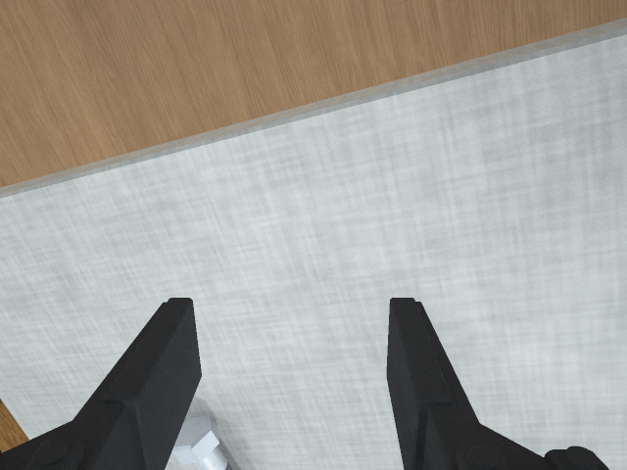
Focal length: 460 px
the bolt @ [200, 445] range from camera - 26.8 cm
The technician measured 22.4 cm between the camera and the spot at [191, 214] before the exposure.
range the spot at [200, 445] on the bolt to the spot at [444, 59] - 82.8 cm
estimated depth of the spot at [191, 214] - 22.4 cm
